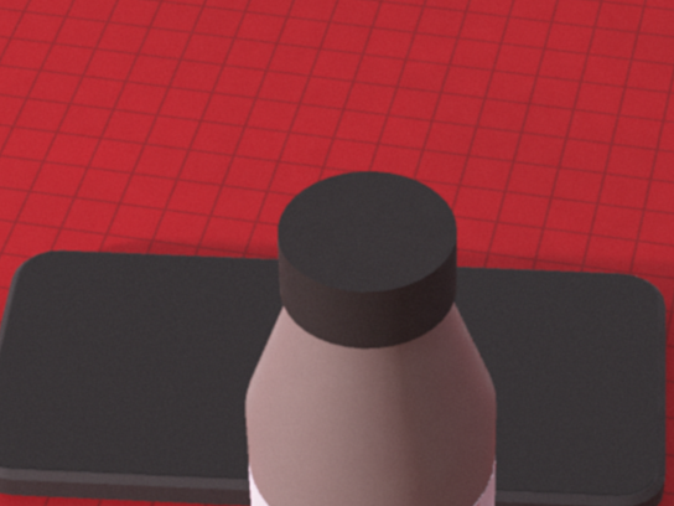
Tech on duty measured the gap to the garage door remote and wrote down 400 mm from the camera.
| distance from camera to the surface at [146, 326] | 623 mm. |
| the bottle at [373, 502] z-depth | 470 mm. |
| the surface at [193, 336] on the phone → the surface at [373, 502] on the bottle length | 157 mm. |
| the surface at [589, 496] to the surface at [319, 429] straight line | 131 mm. |
